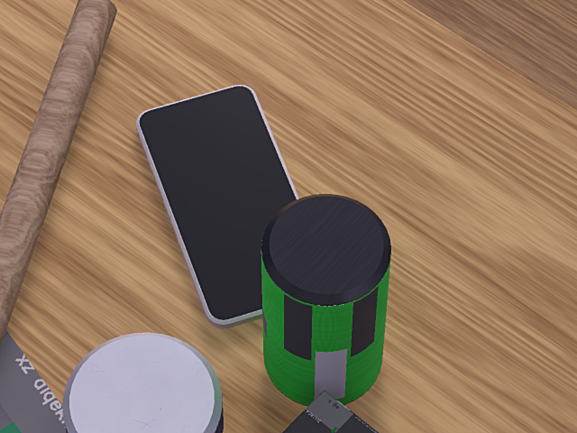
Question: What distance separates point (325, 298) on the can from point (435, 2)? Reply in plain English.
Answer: Point (325, 298) on the can and point (435, 2) are 1.466 metres apart.

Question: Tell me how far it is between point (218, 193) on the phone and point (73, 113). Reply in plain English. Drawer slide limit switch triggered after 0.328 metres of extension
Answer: Straight-line distance, point (218, 193) on the phone to point (73, 113): 0.099 metres.

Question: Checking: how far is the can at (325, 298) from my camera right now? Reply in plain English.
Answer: The camera sees the can at (325, 298) at a depth of 1.01 metres.

